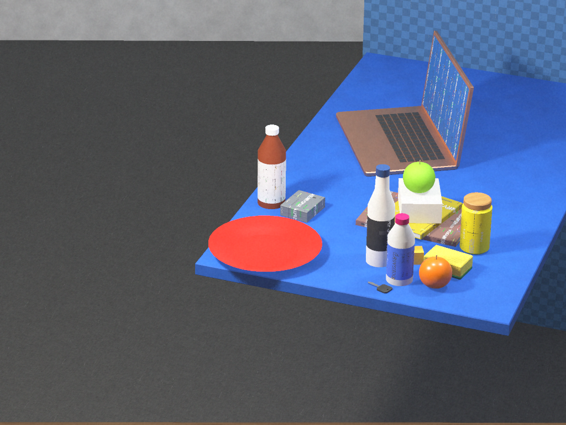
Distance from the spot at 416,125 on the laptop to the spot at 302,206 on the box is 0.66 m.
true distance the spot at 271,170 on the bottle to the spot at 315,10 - 3.43 m.
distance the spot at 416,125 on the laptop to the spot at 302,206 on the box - 0.66 m.
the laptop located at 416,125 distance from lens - 6.02 m.
